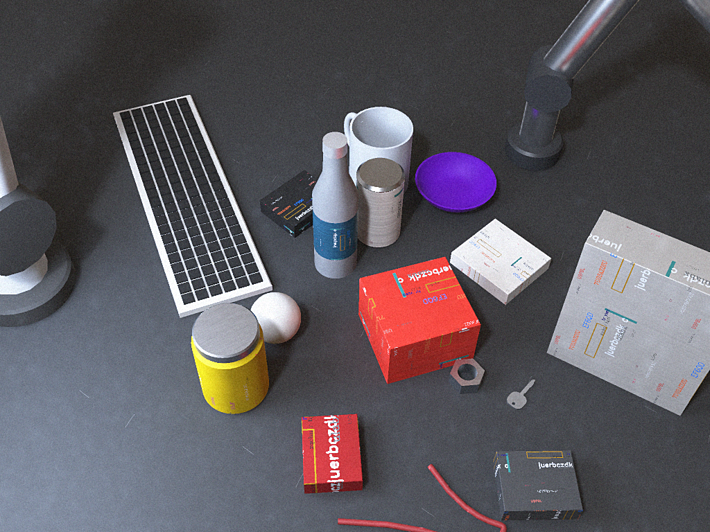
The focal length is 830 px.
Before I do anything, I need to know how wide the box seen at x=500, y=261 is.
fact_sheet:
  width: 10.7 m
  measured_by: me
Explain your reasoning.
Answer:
10.7 m can't be right, so I'll go by the picture.
Depth ≈ 116.1 cm
Endpoints: (470, 237), (530, 283)
Size in pixels = √((530 - 470)² + (283 - 237)²) = 76 px
Actual size = depth · size in pixels / focal length = 116.1 · 76 / 830 = 10.6 cm
